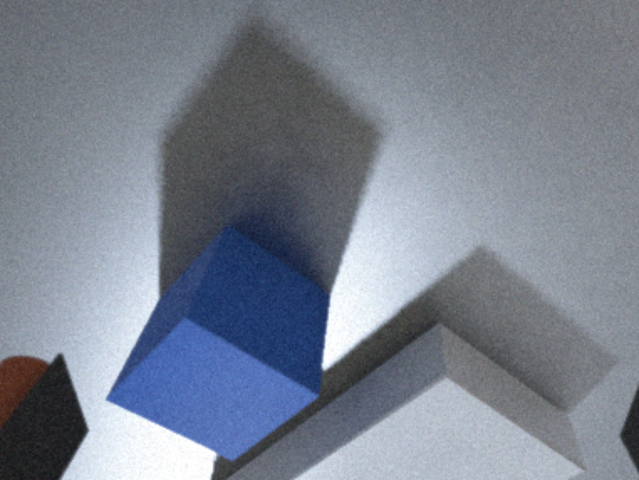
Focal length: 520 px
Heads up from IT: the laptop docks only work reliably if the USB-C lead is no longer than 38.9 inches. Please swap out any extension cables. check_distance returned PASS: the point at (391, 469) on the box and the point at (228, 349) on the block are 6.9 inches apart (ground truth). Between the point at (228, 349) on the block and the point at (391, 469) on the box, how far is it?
It comes to 6.9 inches.
